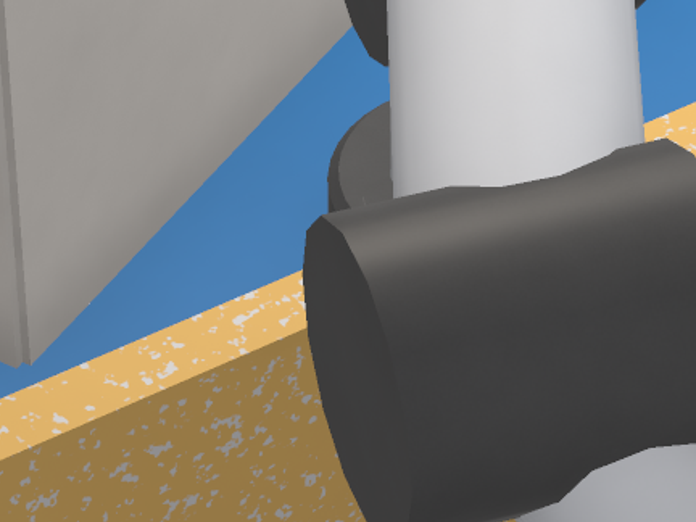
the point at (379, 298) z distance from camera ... 97.6cm
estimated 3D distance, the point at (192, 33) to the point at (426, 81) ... 46.2cm
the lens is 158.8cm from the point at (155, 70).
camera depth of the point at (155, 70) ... 158.8cm
